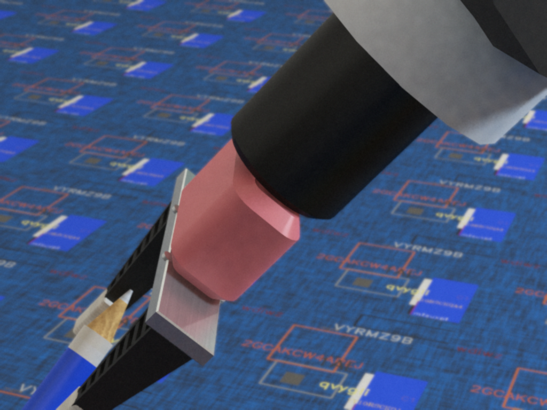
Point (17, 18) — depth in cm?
249.4
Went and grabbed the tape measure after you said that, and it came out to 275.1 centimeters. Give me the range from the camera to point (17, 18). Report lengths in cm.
275.1
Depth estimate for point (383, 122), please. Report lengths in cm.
40.3
